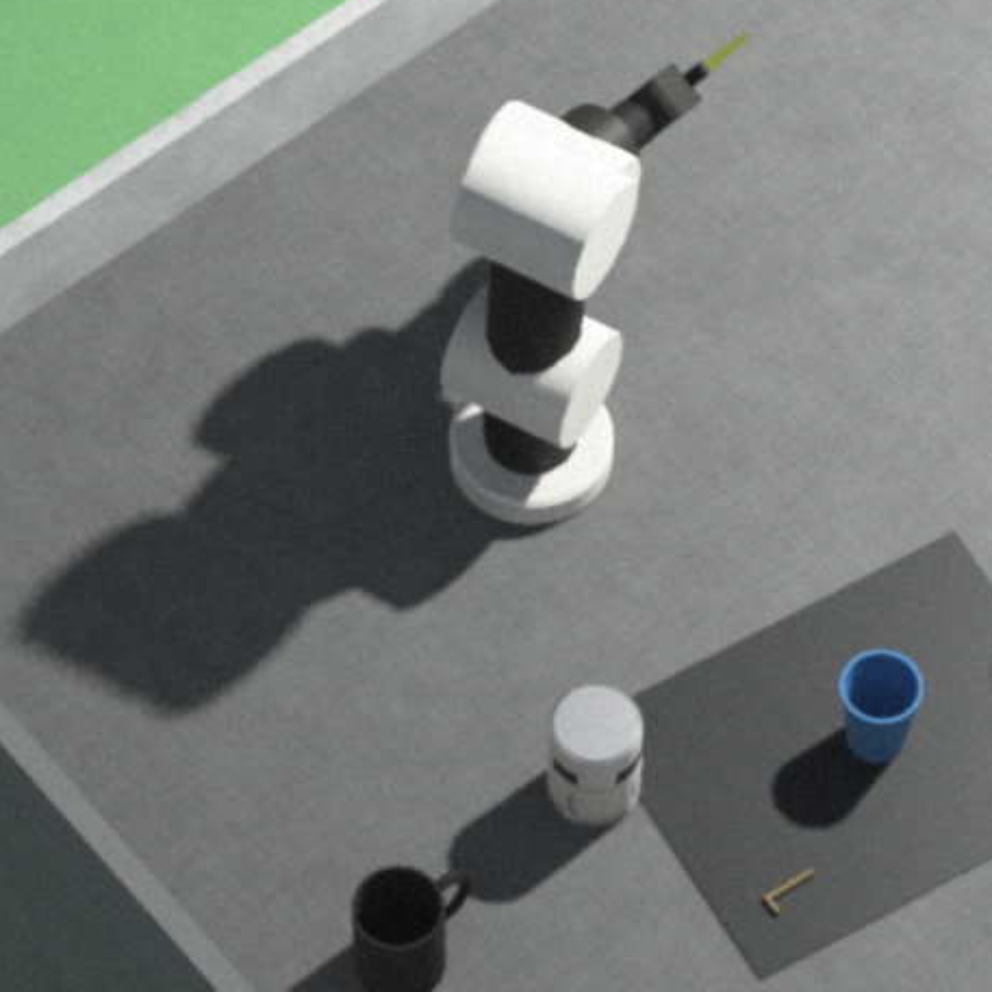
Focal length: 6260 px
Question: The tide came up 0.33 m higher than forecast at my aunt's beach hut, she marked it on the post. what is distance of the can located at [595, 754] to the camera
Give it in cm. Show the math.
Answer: True span ~ 7.0 cm
Edge pixels: (550, 753), (639, 757)
Span in the image = sqrt((639 - 550)**2 + (757 - 753)**2) = 89 px
Depth = focal length * true span / span in the image = 6260 * 7.0 / 89 = 492.4 cm
